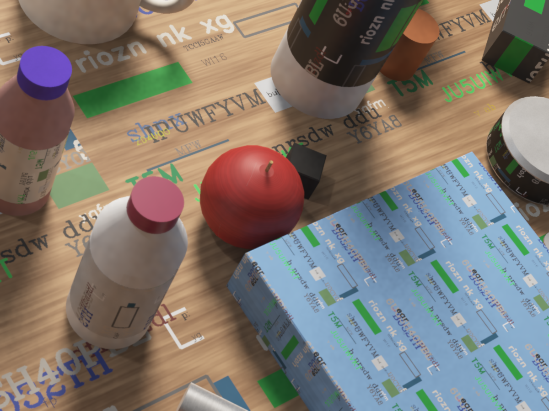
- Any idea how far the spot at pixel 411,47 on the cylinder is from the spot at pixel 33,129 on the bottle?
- around 33.8 centimetres
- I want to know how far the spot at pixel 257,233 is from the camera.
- around 80.5 centimetres
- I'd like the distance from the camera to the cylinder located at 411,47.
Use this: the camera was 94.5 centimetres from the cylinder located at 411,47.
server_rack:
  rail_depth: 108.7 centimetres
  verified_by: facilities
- 94.5 centimetres
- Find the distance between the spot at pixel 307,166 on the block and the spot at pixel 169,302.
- around 14.4 centimetres
